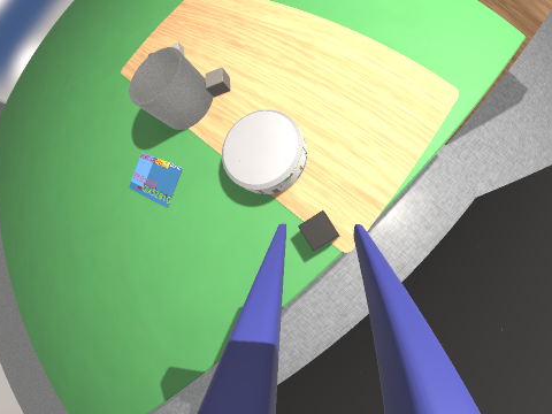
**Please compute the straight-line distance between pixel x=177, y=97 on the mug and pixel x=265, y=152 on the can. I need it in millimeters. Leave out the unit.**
123

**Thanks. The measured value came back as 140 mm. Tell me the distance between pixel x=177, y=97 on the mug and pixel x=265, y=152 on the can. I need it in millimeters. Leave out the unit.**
140

